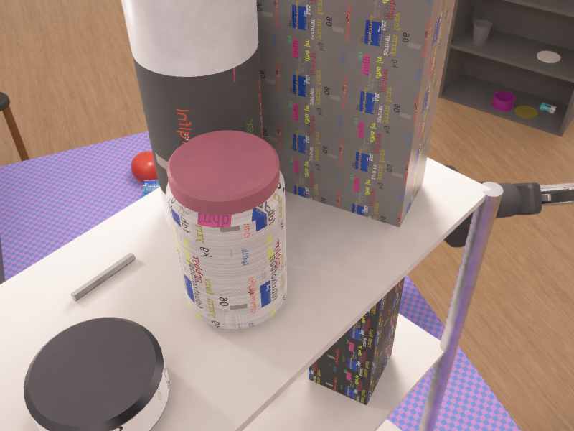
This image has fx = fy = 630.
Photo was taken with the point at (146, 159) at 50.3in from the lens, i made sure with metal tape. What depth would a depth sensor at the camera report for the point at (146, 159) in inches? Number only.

50.3

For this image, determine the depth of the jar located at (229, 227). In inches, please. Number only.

14.8

